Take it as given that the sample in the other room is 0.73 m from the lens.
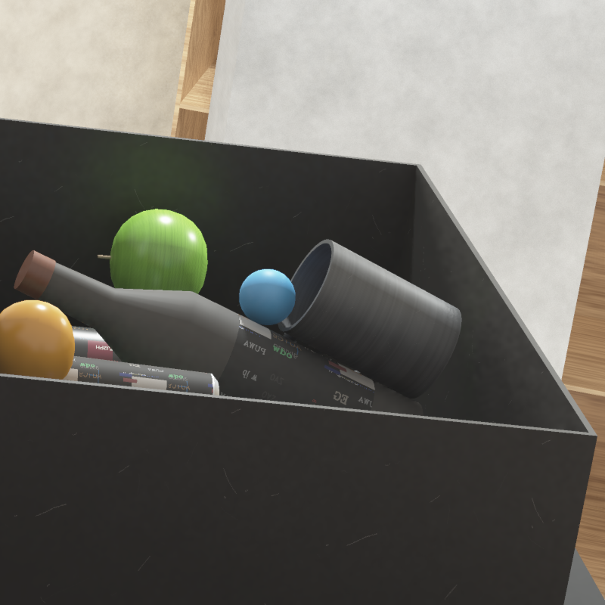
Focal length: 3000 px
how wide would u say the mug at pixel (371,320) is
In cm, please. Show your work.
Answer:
Distance from the camera: about 211.8 cm
Opposite edges: (347, 365), (393, 274)
Size in pixels = sqrt((393 - 347)^2 + (365 - 274)^2) = 102 px
Physical size = distance from the camera * size in pixels / focal length = 211.8 * 102 / 3000 = 7.2 cm
